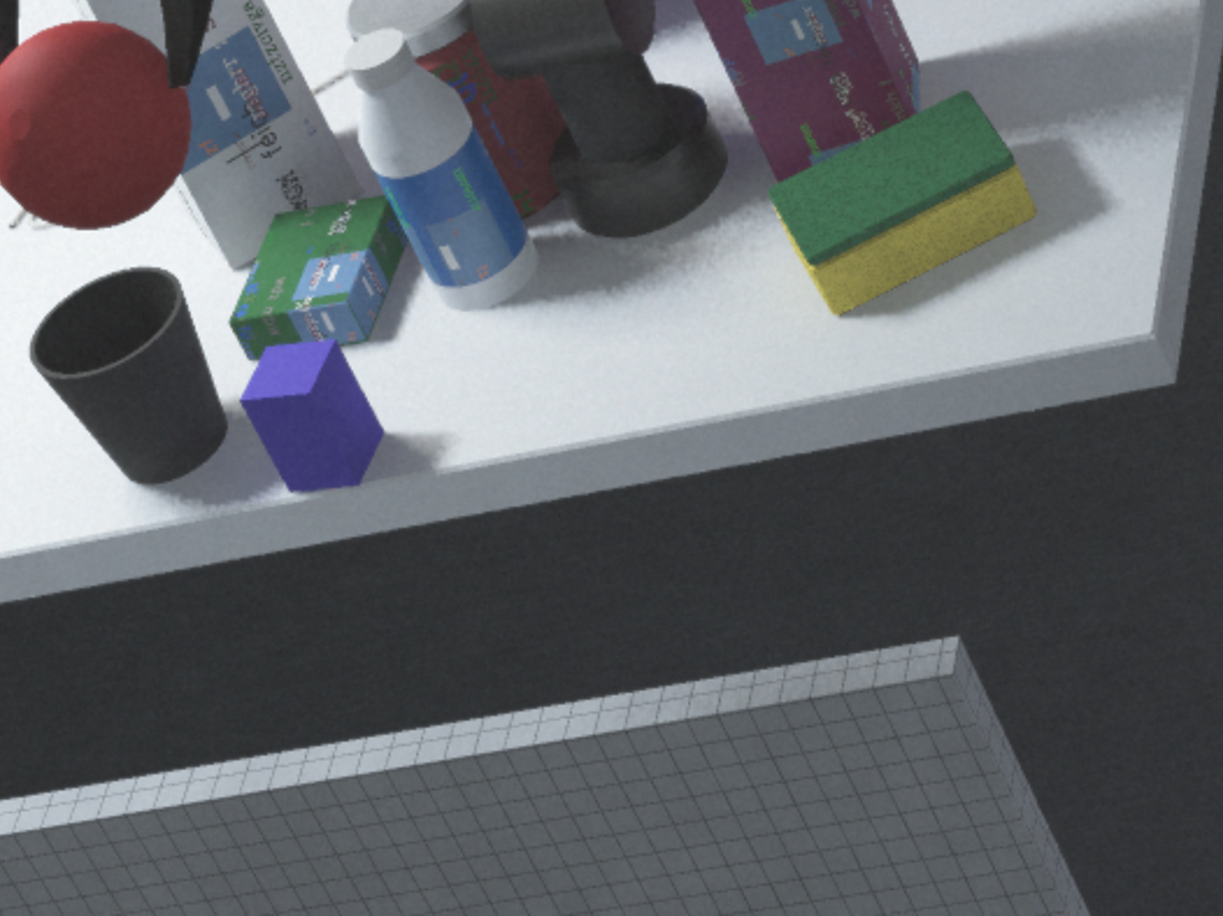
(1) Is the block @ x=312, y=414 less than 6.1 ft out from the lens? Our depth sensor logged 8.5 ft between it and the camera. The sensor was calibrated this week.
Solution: No.
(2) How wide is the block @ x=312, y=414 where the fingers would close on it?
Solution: The width across the block @ x=312, y=414 works out to 0.2 ft.
